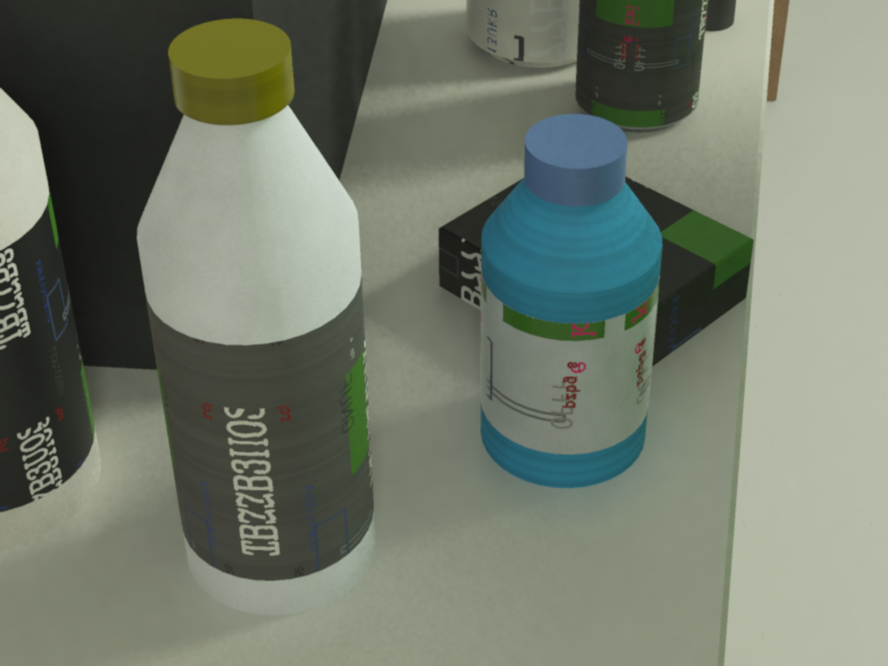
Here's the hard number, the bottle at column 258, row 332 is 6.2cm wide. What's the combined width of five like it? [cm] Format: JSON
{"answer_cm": 31}
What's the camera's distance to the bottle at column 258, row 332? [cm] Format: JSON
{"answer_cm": 46}
